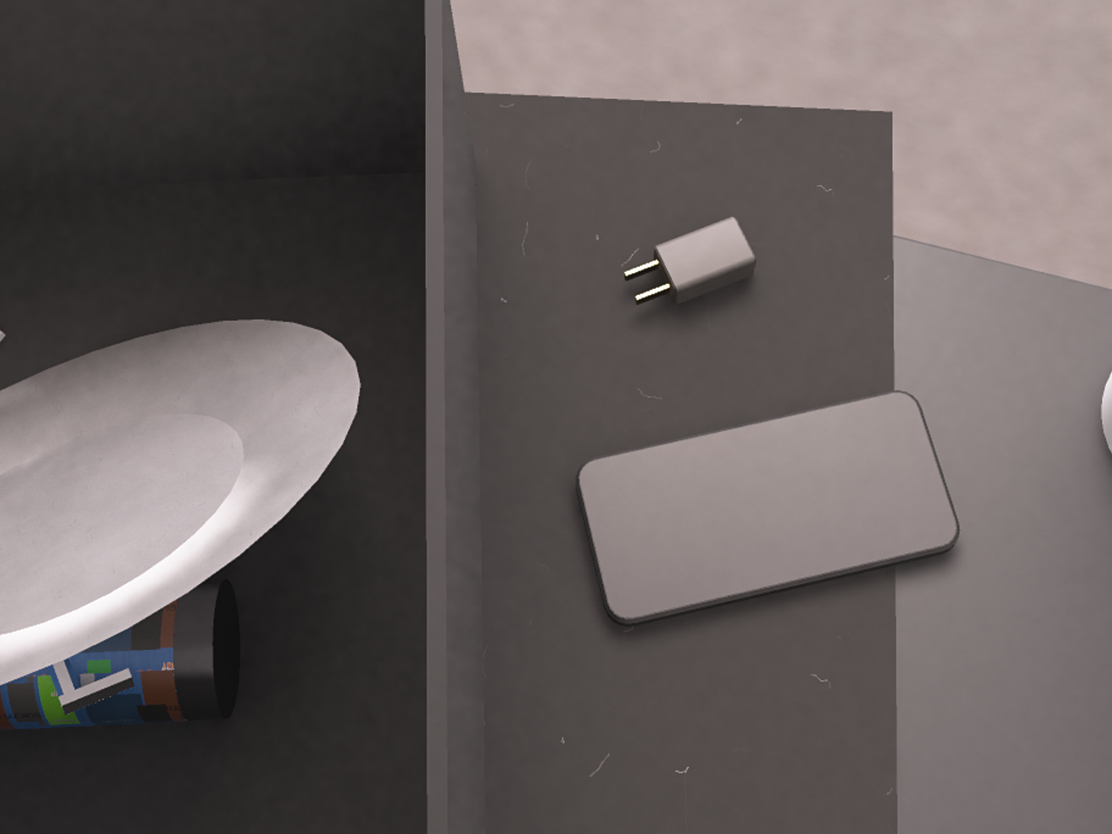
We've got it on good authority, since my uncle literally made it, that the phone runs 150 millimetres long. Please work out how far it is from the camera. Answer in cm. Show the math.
Actual span = 15.0 cm, as given
Edges: (591, 547), (939, 466)
Span in the image = sqrt((939 - 591)^2 + (547 - 466)^2) = 357 px
Focal length: about 1840 px
Distance = focal length * actual span / span in the image = 1840 * 15.0 / 357 = 77.3 cm
